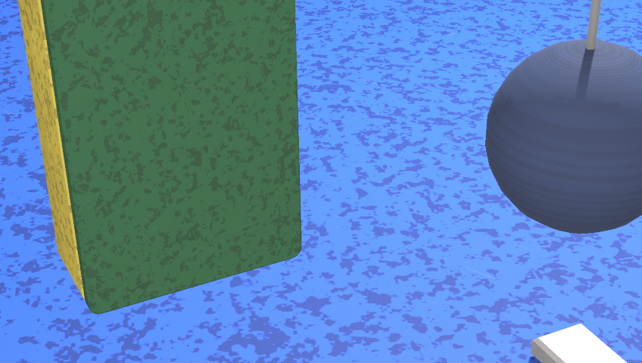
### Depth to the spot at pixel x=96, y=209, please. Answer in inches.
11.8 inches

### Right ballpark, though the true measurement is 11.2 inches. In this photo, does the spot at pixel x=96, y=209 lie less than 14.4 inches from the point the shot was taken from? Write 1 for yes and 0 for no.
1

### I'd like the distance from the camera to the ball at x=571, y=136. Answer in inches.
12.9 inches

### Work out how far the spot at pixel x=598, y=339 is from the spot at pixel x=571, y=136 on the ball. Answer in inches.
8.2 inches

